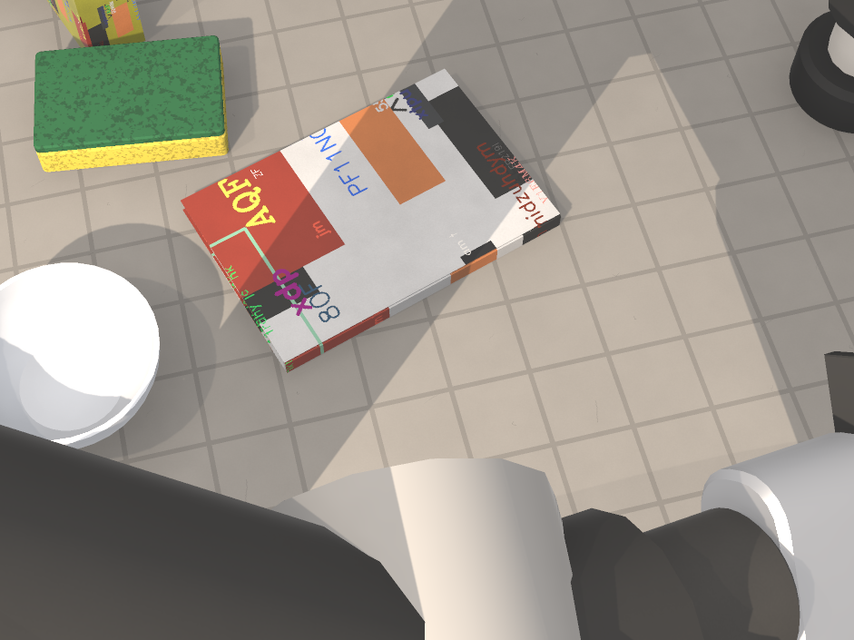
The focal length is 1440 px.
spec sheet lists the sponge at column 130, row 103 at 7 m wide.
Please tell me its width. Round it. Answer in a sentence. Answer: About 7 centimeters, going by the photo. Is 7 m a typo?
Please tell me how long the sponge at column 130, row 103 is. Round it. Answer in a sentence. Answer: It's about 11 centimeters long.
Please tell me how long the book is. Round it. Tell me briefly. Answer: Probably 18 centimeters.
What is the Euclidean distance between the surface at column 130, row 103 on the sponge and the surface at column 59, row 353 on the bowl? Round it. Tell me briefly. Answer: Estimated: 15 centimeters.
